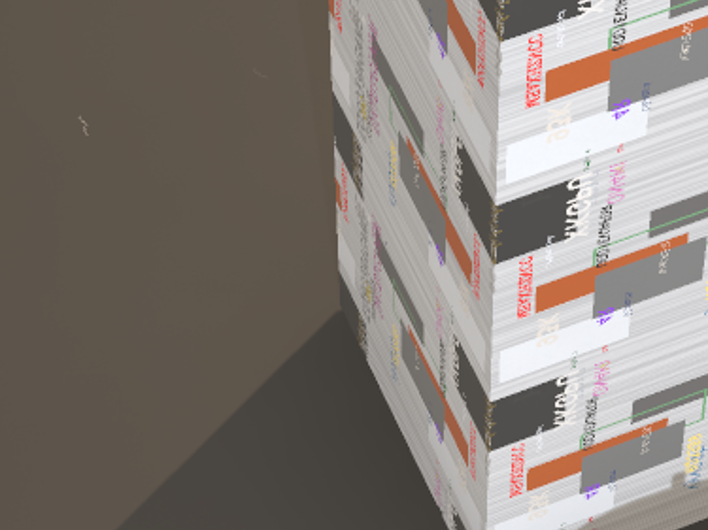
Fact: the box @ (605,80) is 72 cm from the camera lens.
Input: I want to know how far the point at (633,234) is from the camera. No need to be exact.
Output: Approx. 77 cm
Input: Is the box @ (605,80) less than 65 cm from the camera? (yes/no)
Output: No
